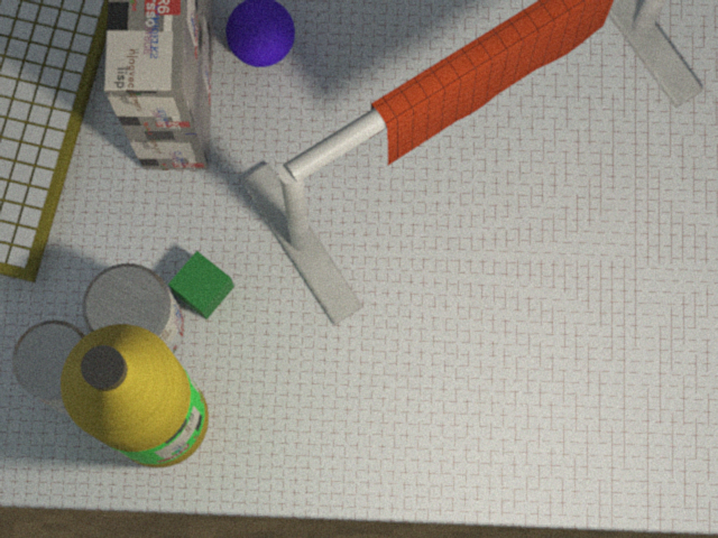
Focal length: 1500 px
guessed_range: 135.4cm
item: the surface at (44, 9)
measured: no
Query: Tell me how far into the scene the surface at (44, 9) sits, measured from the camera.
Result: around 139.6cm
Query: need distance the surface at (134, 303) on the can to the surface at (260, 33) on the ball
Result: around 28cm
